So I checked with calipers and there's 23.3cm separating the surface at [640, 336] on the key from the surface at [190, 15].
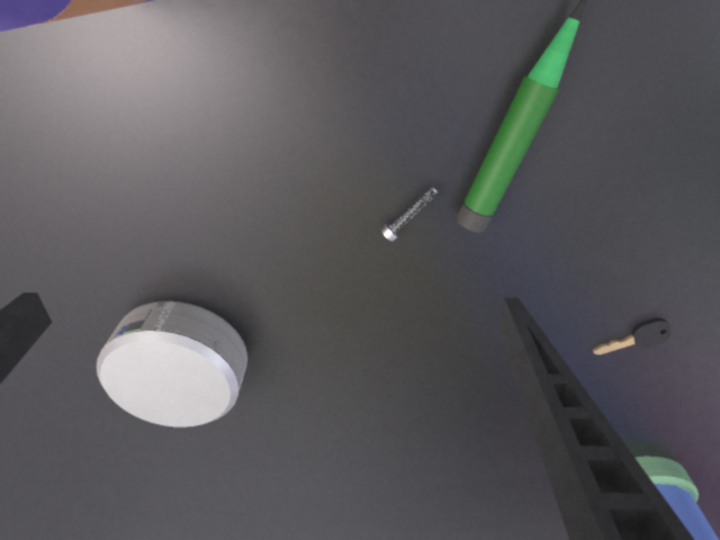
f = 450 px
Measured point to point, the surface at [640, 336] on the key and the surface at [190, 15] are 23.3cm apart.
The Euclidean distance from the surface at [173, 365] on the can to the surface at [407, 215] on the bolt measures 12cm.
